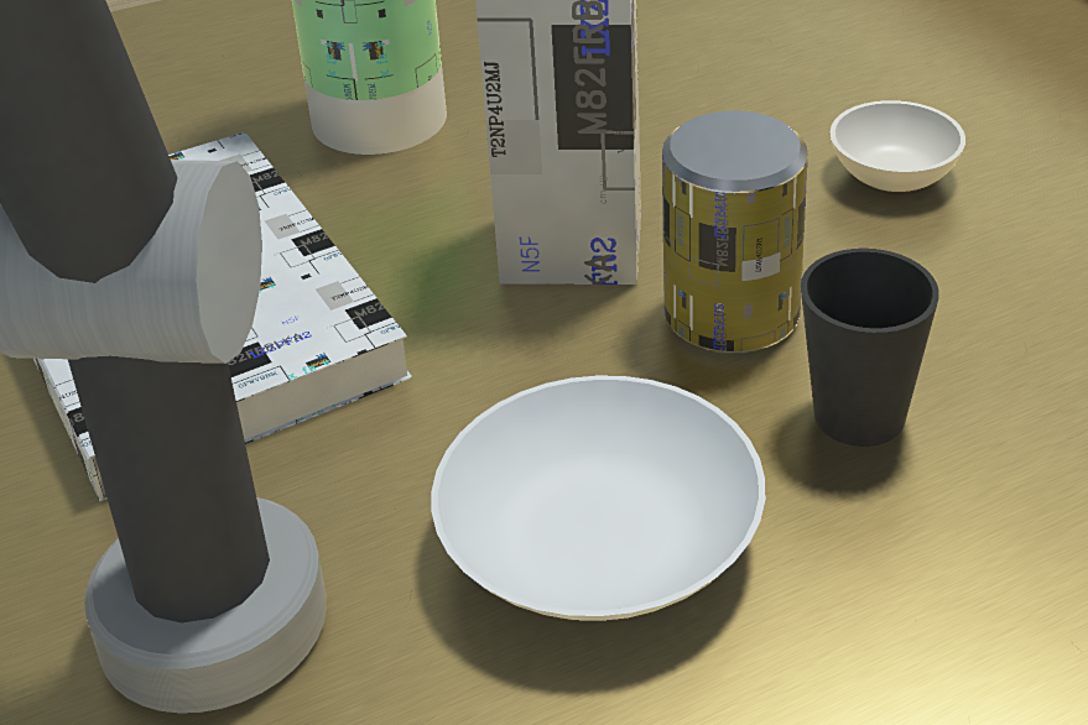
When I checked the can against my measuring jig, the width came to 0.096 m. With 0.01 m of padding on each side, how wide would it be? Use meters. 0.116 m.
